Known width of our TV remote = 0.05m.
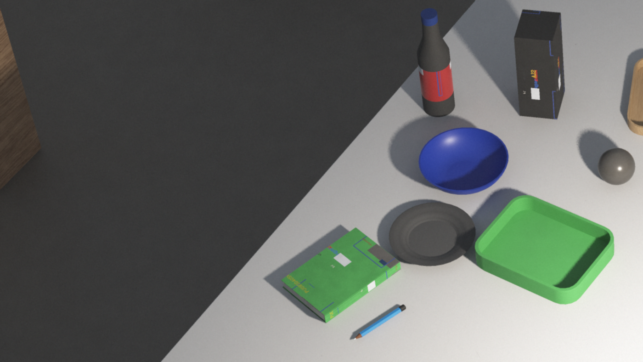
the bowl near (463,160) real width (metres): 0.16
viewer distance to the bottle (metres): 3.98
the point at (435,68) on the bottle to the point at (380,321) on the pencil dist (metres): 0.53
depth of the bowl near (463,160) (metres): 3.97
